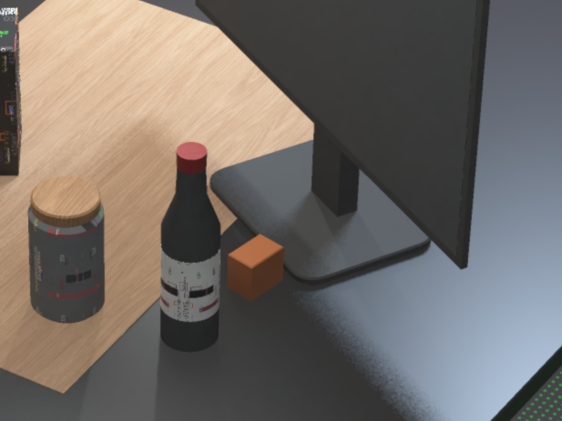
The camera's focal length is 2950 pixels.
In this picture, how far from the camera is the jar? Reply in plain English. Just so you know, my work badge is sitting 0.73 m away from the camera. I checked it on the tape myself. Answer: The distance between the lens and the jar is 2.97 m.
